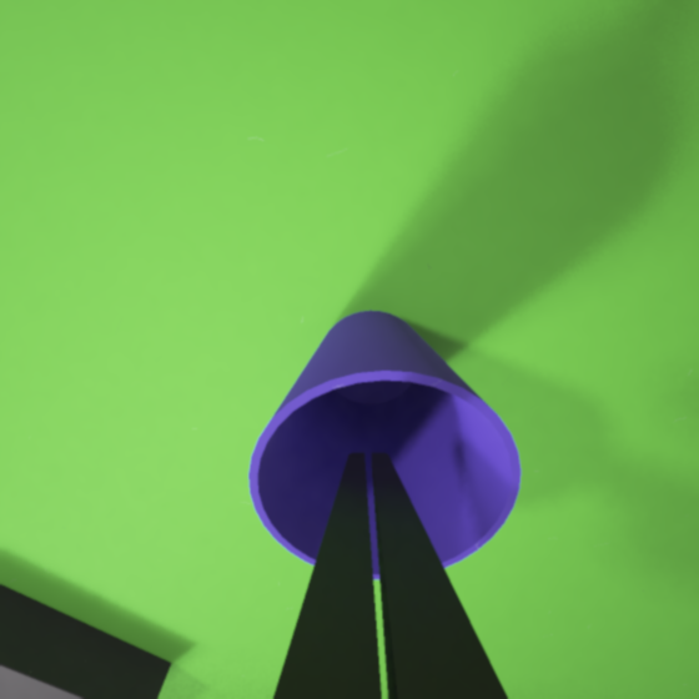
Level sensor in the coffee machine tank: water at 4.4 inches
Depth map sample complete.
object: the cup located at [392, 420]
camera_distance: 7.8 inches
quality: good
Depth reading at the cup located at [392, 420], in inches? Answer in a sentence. The cup located at [392, 420] has a depth from the camera of 7.8 inches.
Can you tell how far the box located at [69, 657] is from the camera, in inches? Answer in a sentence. The z-distance from the camera to the box located at [69, 657] is 11.5 inches.
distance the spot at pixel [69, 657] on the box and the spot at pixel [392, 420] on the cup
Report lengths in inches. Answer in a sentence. The 3D distance between the spot at pixel [69, 657] on the box and the spot at pixel [392, 420] on the cup comes to 13.8 inches.
